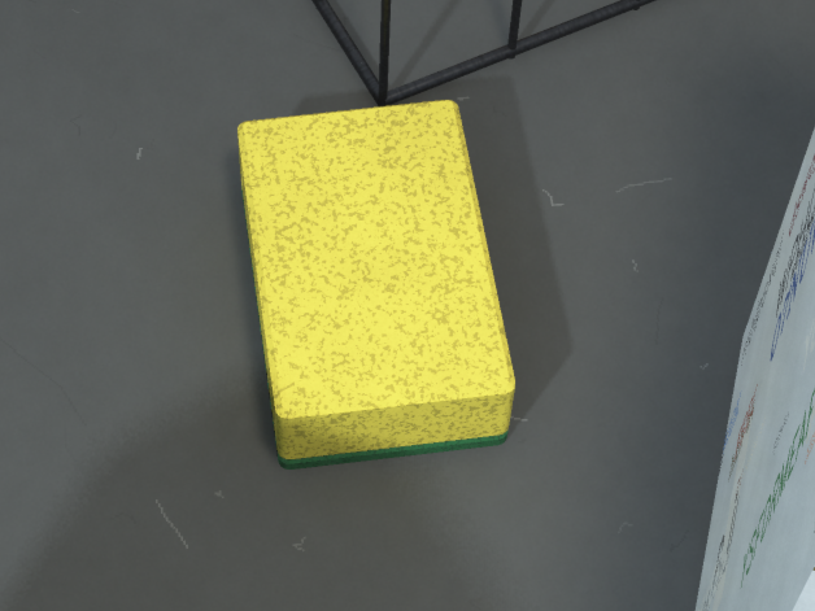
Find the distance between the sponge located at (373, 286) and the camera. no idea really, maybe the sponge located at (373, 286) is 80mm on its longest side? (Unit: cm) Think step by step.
Real size ≈ 11.8 cm
Endpoints: (354, 109), (401, 456)
Apparent size = √((401 − 354)² + (456 − 109)²) = 350 px
Focal length ≈ 1990 px
Depth = focal length × real size / apparent size = 1990 × 11.8 / 350 = 67.1 cm
